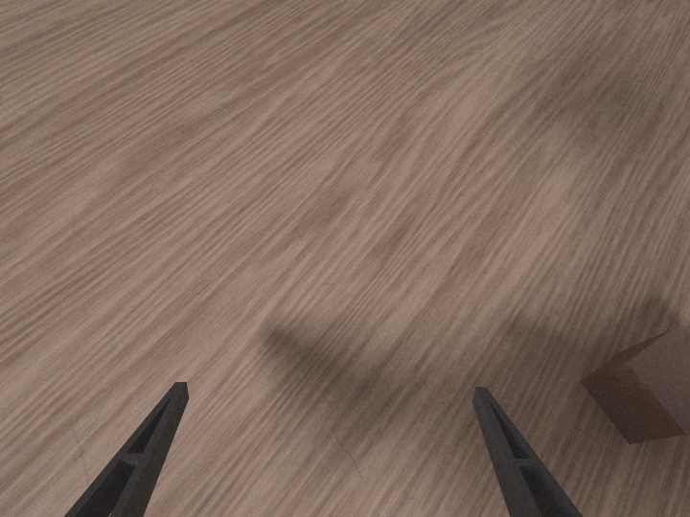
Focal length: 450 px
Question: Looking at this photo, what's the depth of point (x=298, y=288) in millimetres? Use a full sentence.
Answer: The z-distance from the camera to point (x=298, y=288) is 194mm.

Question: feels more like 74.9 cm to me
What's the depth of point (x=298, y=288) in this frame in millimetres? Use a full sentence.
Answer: The distance from the camera to point (x=298, y=288) is 194mm.

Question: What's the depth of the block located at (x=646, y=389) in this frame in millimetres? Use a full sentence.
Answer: The scene depth at the block located at (x=646, y=389) is 164mm.

